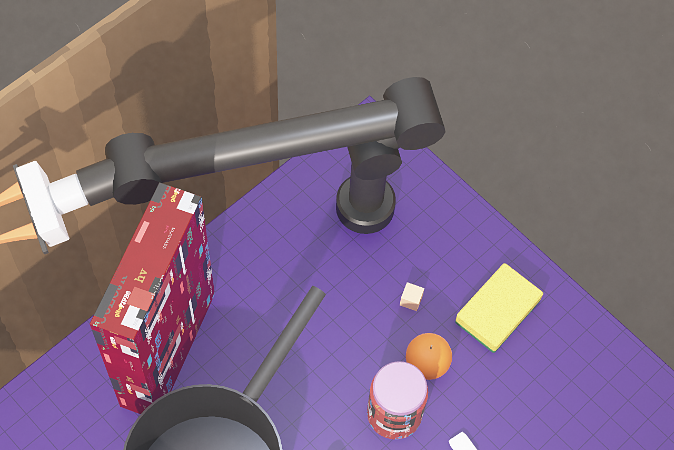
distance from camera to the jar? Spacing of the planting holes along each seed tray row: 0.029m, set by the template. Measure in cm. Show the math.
True size ≈ 7.2 cm
Opposite edges: (369, 393), (424, 407)
Size in pixels = √((424 - 369)² + (407 - 393)²) = 57 px
Focal length ≈ 1300 px
Distance = focal length · true size / size in pixels = 1300 · 7.2 / 57 = 164.2 cm
